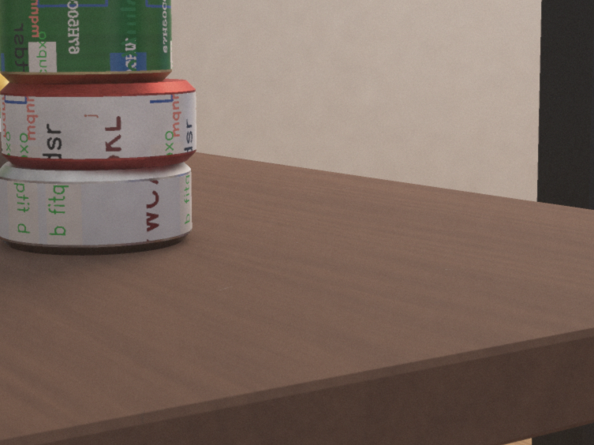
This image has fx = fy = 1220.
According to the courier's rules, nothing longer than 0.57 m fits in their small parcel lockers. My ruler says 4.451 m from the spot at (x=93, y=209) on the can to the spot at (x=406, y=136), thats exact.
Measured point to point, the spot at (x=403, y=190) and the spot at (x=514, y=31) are 4.105 m apart.
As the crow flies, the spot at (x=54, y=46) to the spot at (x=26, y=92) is 0.028 m.
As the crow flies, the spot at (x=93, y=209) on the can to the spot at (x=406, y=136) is 4.451 m.
